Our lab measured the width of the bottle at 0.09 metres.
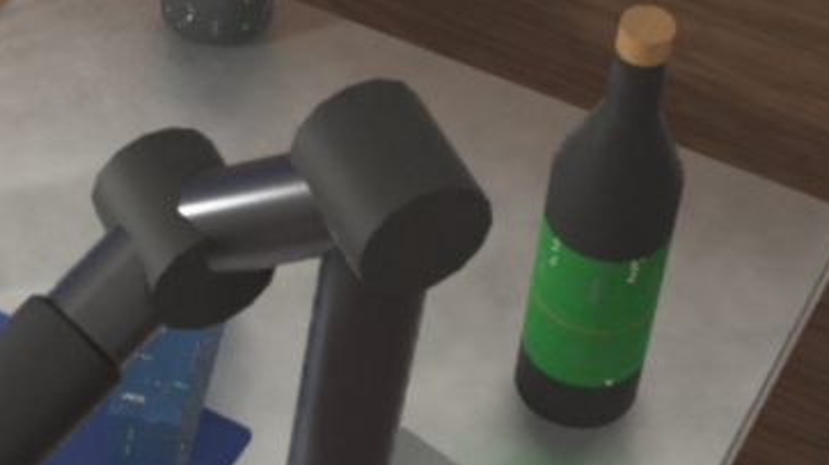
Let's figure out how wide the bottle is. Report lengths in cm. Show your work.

Real span = 9.0 cm (given)
No estimate is needed, so the answer is 9.0 cm.
